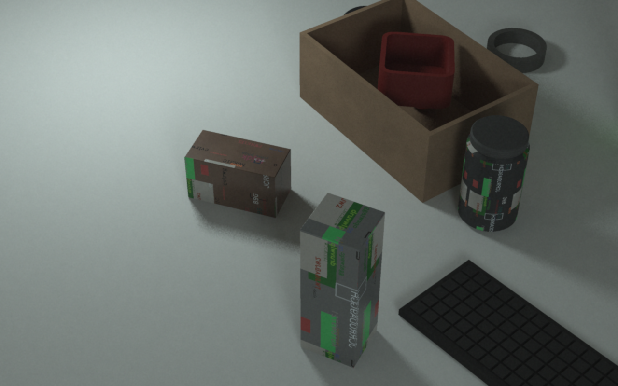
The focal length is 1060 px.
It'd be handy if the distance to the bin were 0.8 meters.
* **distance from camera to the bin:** 1.6 meters
